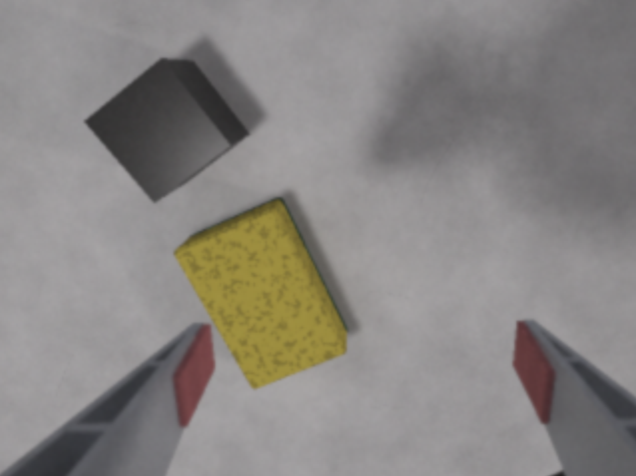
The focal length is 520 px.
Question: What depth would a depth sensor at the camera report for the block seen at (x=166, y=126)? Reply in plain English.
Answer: 25.3 cm or so.

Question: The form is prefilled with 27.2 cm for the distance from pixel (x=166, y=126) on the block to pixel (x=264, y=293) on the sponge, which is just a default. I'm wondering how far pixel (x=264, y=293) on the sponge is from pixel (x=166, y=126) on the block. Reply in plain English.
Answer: 10.3 cm or so.

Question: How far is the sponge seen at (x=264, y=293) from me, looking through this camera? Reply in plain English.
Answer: Somewhere near 29.5 cm.

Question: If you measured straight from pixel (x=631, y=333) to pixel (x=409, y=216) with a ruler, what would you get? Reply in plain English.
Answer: 16.5 cm or so.

